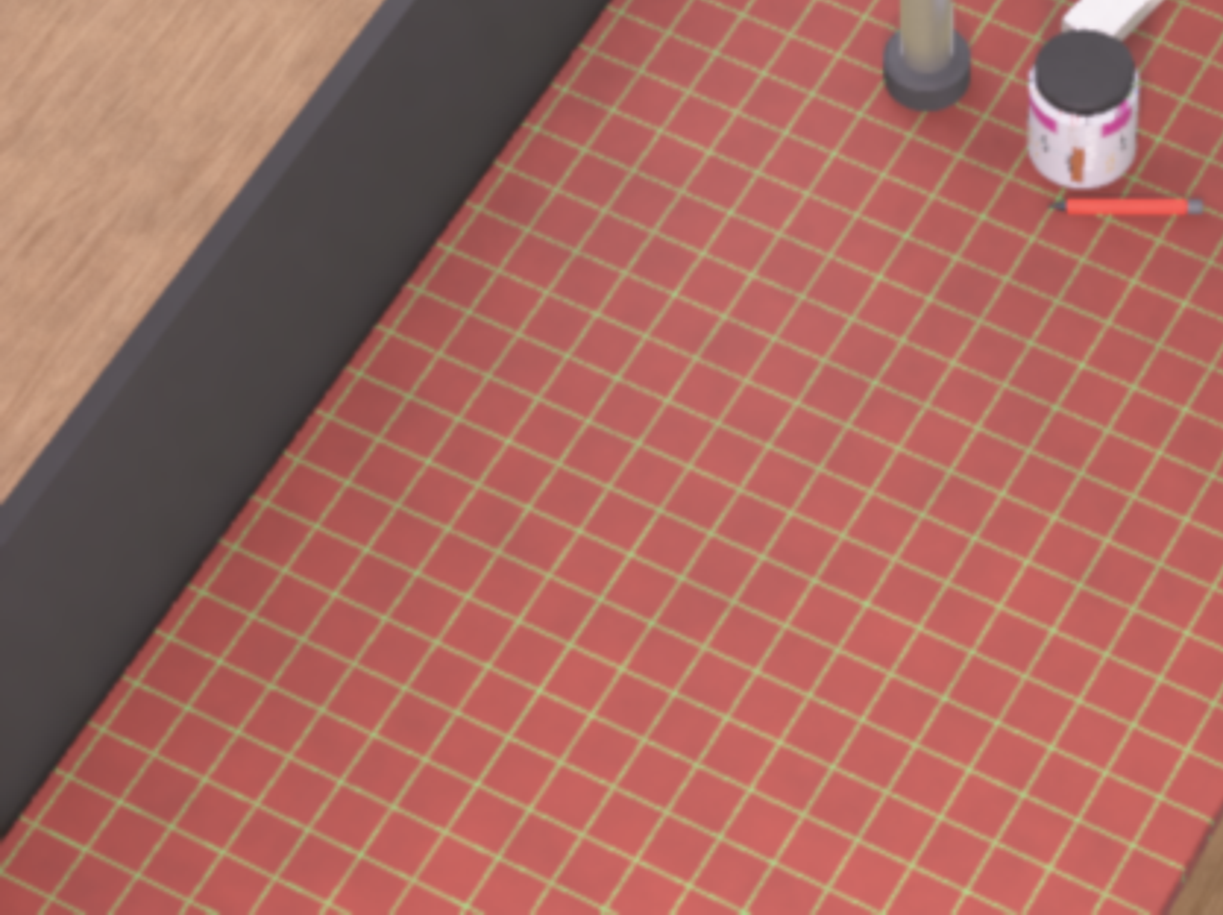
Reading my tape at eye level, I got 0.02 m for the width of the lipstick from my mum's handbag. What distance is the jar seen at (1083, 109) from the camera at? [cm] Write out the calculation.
Actual size: about 12.3 cm
Edges: (1083, 30), (1083, 186)
Size in the image = 186 - 30 = 156 px
Focal length: about 4910 px
Depth = focal length * actual size / size in the image = 4910 * 12.3 / 156 = 387.1 cm
